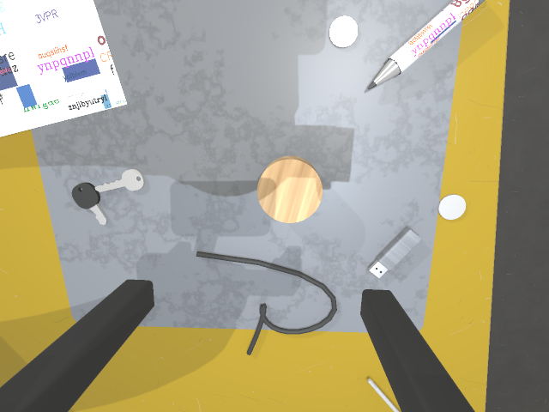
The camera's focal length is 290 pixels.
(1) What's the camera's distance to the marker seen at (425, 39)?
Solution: Depth: 20.6cm.
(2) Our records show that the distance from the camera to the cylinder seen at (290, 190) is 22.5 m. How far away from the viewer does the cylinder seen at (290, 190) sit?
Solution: It looks closer to 22.5cm, so I'd double-check that 22.5 m.
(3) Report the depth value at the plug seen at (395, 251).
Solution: Approximately 25.3cm.
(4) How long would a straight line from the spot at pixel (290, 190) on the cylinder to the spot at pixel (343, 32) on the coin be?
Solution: Somewhere around 12.4cm.
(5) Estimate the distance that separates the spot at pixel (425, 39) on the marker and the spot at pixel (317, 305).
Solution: That's roughly 23.5cm.
